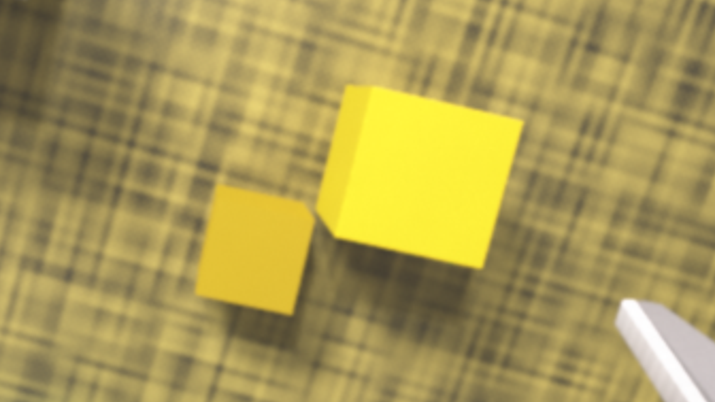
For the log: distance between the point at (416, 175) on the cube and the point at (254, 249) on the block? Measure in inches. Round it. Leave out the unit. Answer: 2
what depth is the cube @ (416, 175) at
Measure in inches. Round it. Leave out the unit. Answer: 8
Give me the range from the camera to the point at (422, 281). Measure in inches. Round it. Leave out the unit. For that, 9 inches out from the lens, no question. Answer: 9
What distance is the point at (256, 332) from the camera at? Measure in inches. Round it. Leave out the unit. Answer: 9
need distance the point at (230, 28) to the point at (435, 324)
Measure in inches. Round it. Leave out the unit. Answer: 4
